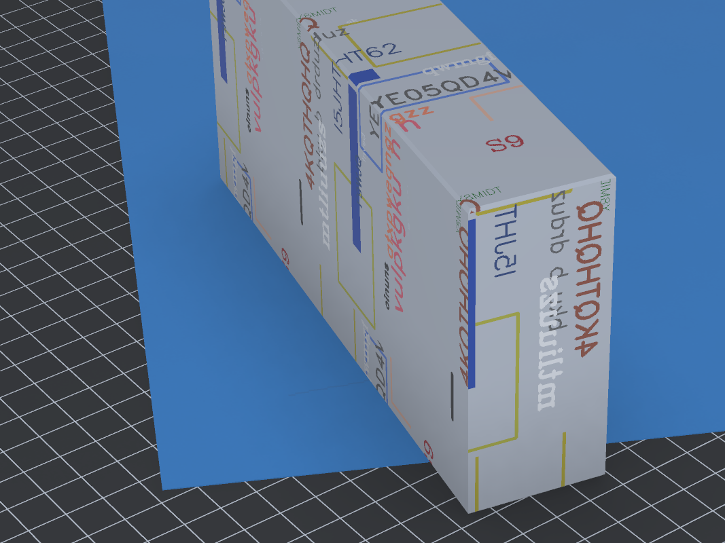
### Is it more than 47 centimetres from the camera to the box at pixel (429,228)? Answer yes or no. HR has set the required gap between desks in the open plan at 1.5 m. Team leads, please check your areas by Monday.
yes

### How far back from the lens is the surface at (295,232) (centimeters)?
67.2

